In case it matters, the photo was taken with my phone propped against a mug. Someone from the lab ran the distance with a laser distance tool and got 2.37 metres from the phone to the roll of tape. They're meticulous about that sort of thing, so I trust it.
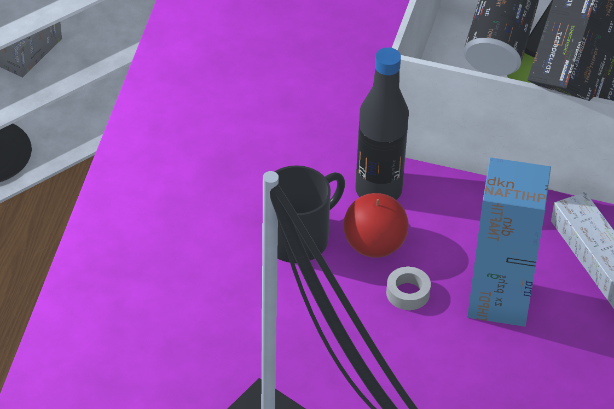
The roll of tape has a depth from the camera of 2.37 metres.
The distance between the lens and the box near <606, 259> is 2.37 metres.
